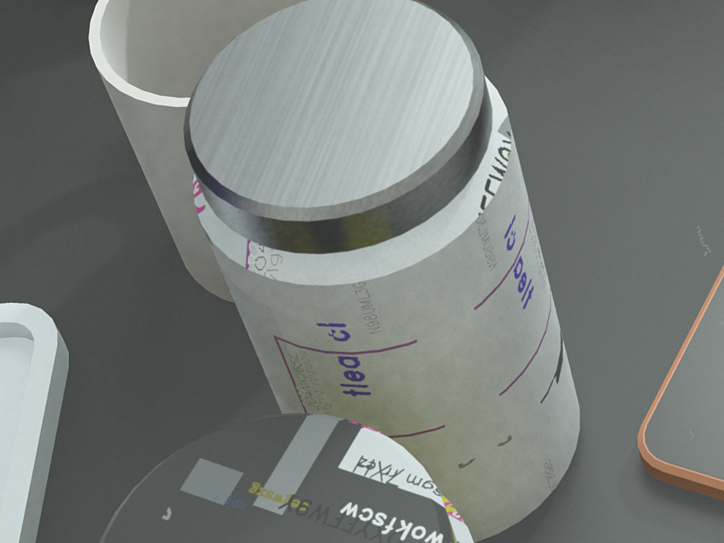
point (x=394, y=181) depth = 45.1 cm
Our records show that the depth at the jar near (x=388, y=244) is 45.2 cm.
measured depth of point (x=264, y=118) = 46.1 cm
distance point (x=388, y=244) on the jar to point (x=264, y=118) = 3.8 cm
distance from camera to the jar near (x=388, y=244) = 45.2 cm
